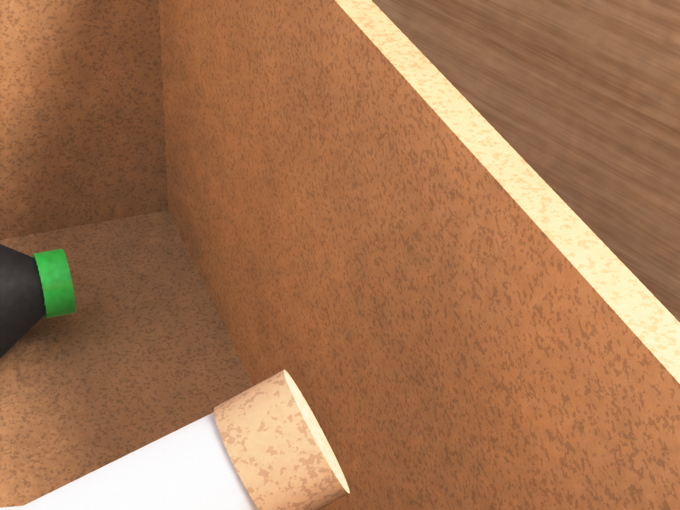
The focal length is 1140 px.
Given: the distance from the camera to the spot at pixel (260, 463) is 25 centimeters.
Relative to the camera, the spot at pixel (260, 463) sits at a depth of 25 centimeters.
